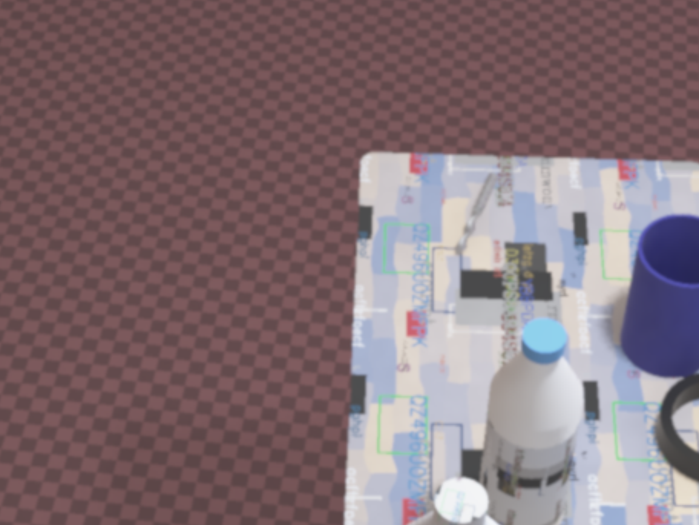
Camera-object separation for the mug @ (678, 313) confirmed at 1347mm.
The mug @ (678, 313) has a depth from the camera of 1347mm.
